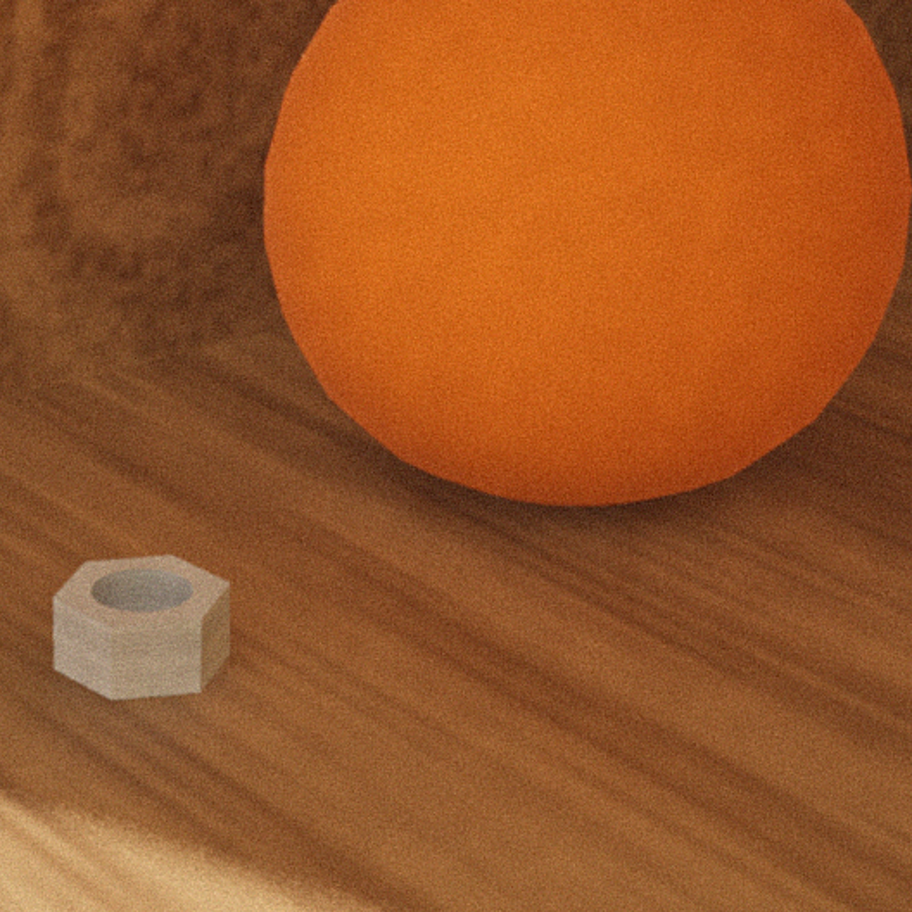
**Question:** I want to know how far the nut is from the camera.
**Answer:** Around 29.9 centimeters.

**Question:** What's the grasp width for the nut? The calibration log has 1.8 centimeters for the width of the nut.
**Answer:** 1.8 centimeters.

